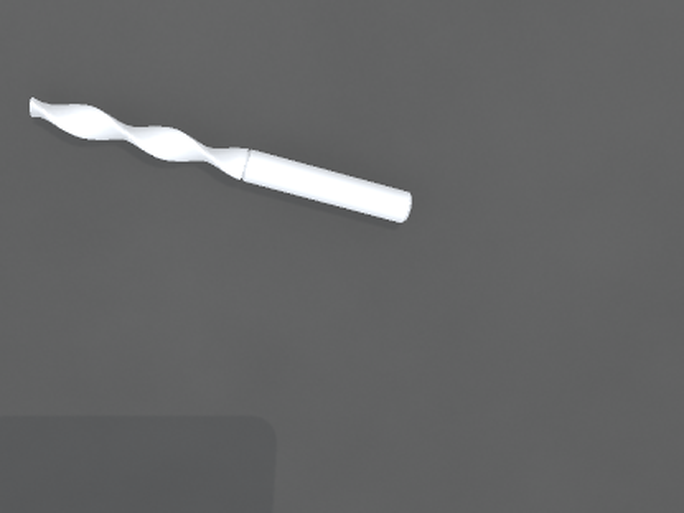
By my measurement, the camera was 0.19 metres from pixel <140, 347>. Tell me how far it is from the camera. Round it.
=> 0.19 metres.
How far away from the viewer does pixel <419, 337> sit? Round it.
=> About 0.19 metres.
